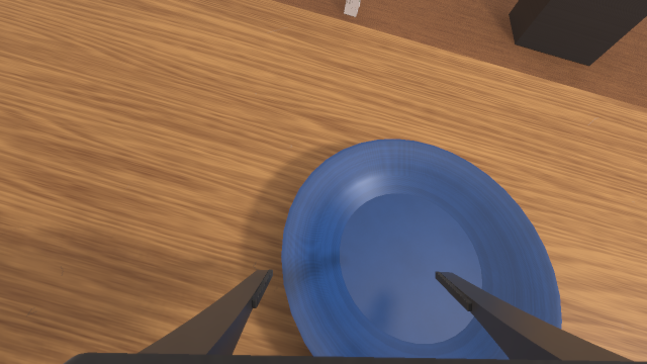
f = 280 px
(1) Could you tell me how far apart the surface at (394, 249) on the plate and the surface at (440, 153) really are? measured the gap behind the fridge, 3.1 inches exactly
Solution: 3.6 inches
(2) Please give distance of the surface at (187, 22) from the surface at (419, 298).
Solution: 13.9 inches
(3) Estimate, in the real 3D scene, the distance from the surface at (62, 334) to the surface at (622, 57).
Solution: 101.2 inches
